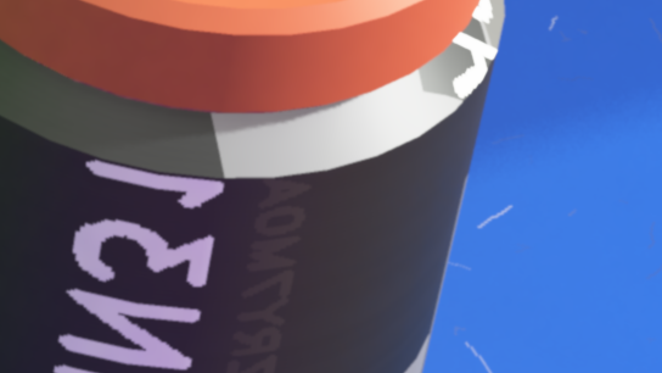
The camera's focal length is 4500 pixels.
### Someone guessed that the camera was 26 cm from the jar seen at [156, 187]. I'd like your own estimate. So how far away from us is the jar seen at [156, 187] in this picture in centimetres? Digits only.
49

